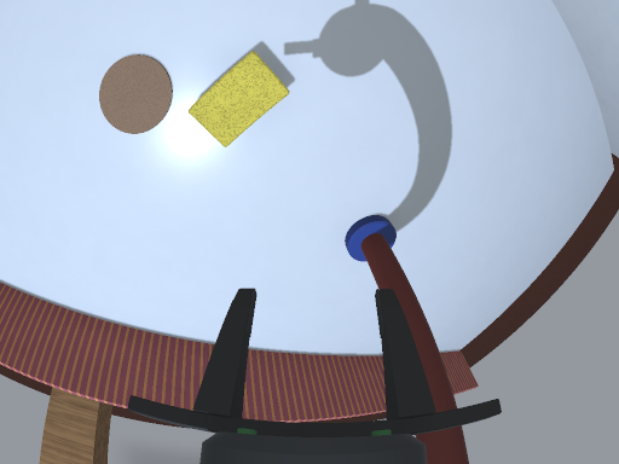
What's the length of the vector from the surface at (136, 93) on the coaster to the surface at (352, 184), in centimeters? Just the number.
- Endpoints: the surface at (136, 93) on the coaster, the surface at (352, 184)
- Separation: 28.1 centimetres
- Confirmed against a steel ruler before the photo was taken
28.1
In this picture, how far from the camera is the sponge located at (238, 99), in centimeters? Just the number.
23
